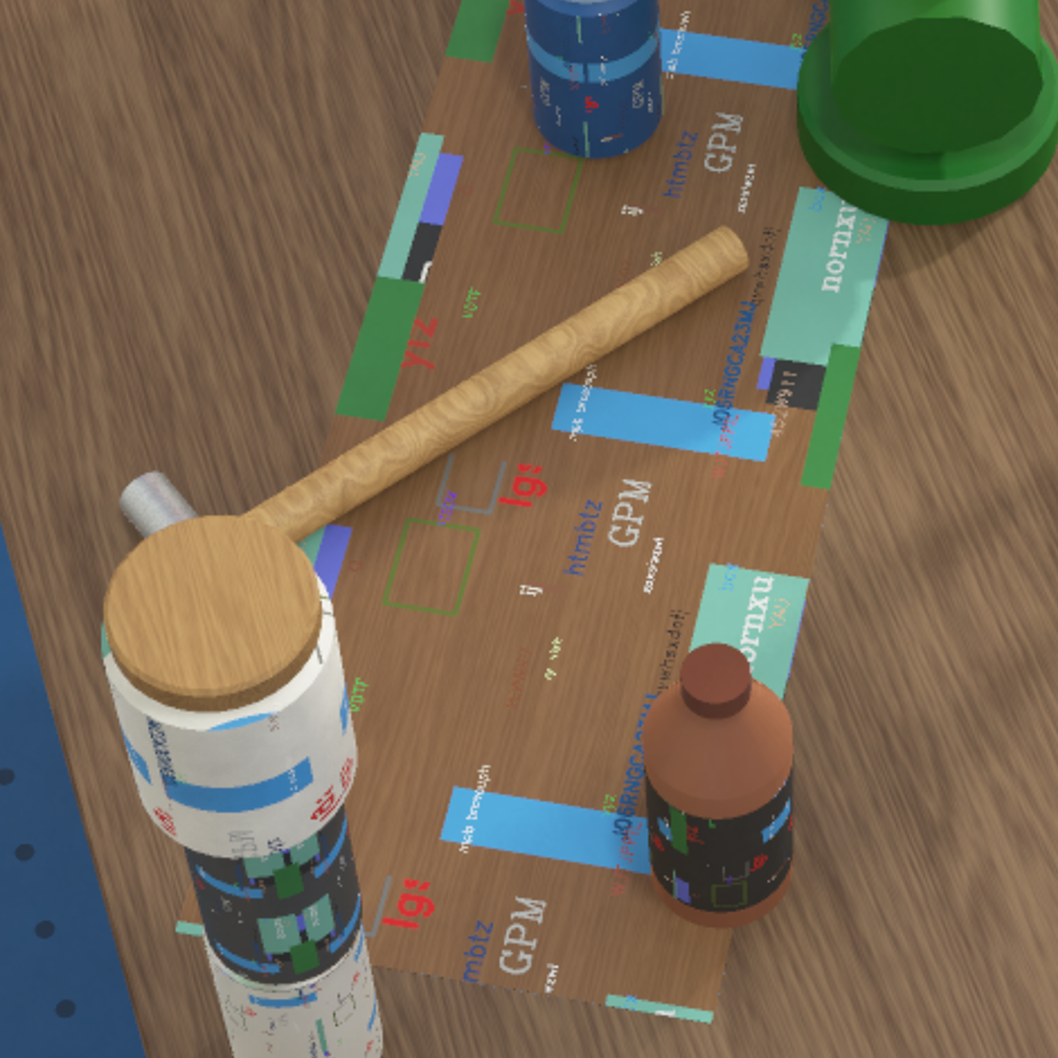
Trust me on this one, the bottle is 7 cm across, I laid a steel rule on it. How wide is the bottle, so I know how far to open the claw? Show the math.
Real span ≈ 7.0 cm (given)
There's nothing to calculate: the width is 7.0 cm.
